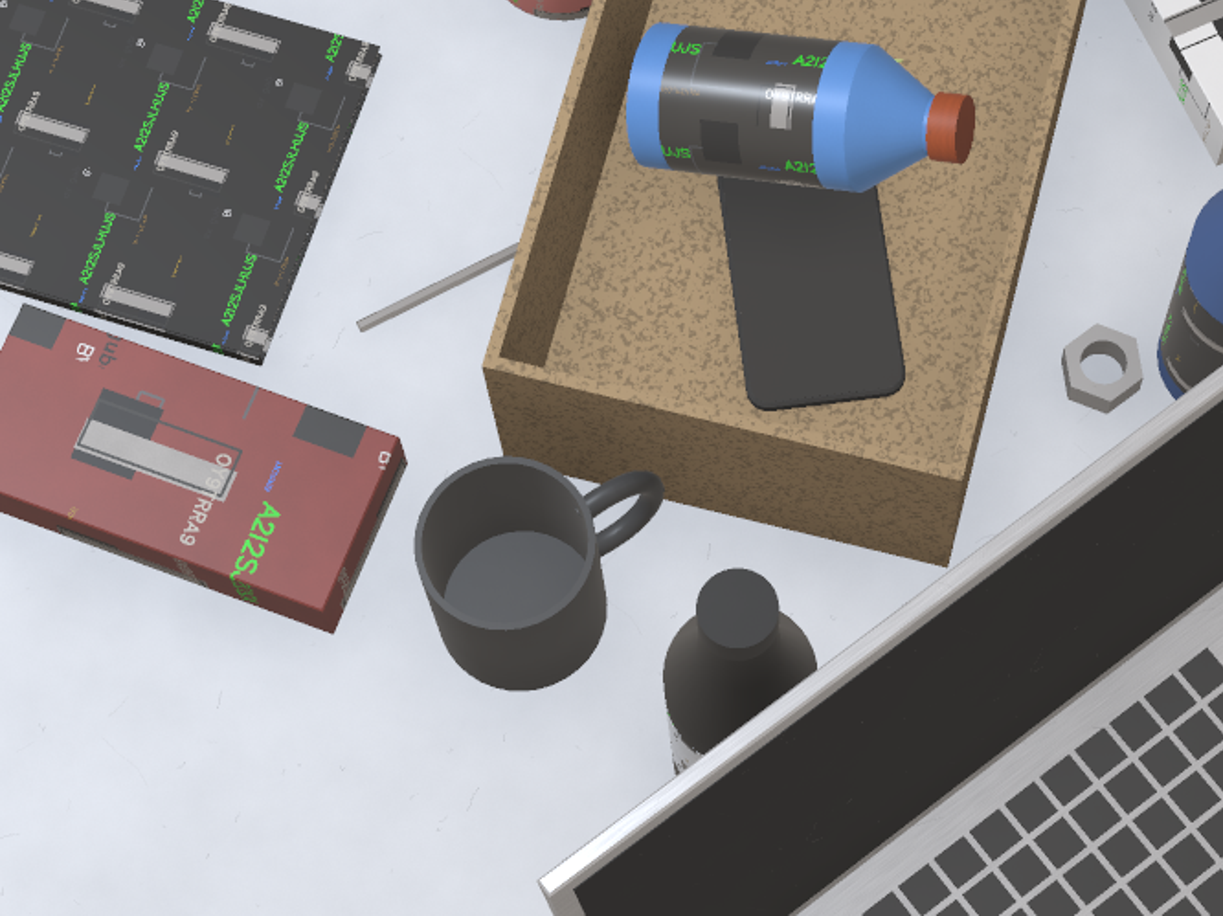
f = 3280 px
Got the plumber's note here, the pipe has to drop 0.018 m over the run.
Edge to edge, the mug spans 0.09 m.
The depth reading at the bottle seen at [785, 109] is 1.41 m.
